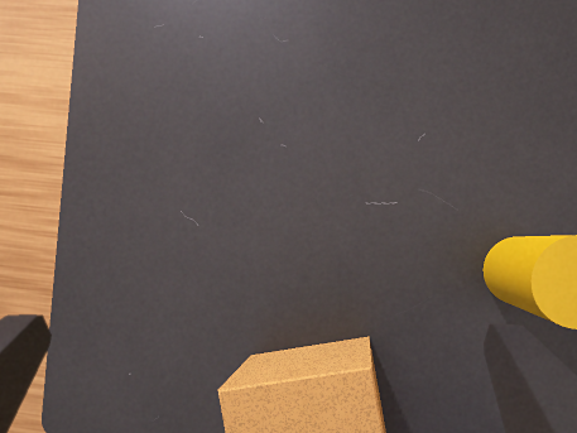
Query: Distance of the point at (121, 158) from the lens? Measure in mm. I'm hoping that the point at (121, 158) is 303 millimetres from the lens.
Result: about 256 millimetres
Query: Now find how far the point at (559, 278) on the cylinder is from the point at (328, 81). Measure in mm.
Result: about 143 millimetres
